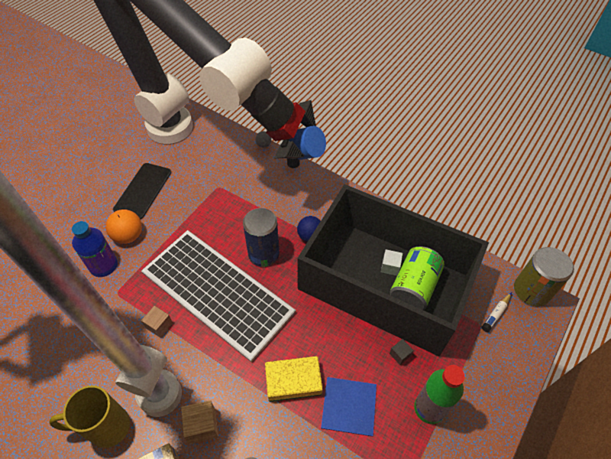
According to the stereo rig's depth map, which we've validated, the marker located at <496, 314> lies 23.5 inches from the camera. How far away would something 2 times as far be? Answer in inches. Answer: 47 inches.
